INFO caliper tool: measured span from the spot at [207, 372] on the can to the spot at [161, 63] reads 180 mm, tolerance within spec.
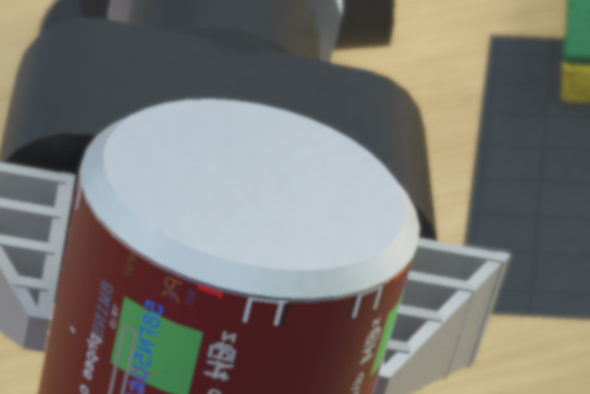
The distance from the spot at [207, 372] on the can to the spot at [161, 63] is 180 mm.
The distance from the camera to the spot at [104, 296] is 589 mm.
